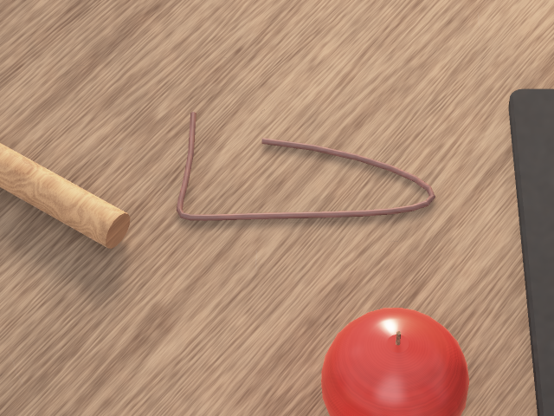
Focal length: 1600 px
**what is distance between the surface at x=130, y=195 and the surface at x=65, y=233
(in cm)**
Estimated: 5 cm.

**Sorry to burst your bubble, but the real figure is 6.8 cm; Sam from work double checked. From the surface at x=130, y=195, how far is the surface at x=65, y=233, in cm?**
Based on your figure, 6.8 cm.

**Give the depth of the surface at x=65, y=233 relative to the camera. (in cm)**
Depth: 138.4 cm.

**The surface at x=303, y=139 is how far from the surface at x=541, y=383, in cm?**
It comes to 32.8 cm.

